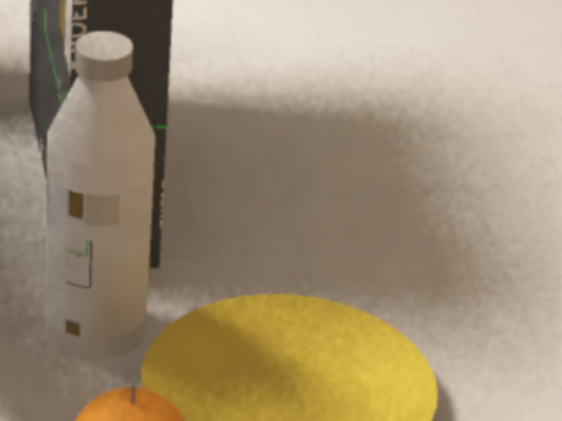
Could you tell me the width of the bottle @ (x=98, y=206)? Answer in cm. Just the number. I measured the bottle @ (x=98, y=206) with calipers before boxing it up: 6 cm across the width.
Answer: 6
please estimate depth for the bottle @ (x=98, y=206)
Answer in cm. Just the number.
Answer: 131
